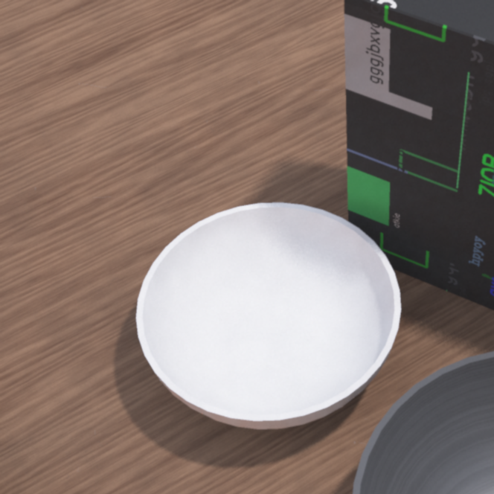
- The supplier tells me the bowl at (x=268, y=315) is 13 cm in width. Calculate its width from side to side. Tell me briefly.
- 13 cm wide.
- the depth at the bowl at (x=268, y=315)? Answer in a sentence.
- That's 60 cm.
